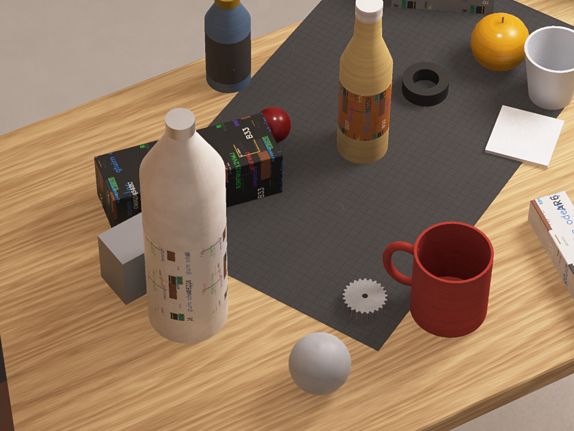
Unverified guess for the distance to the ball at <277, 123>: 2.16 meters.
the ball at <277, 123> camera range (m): 2.56
